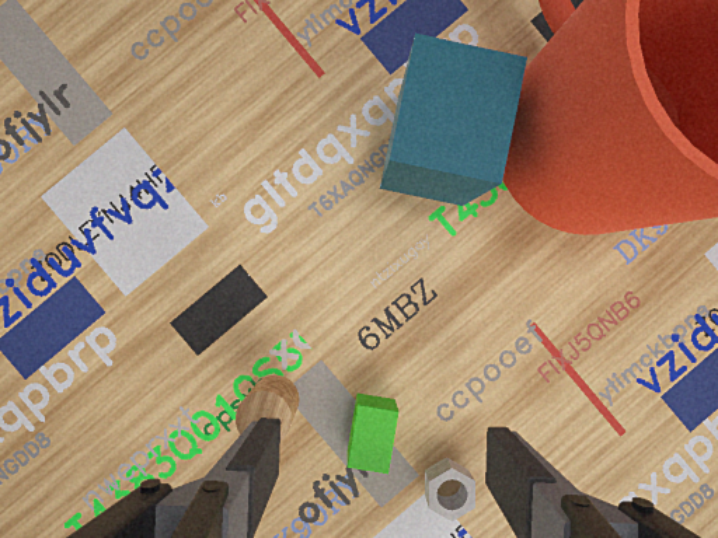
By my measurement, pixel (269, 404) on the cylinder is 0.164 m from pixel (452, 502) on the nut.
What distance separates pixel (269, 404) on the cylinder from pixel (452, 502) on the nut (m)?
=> Straight line: 0.164 m.
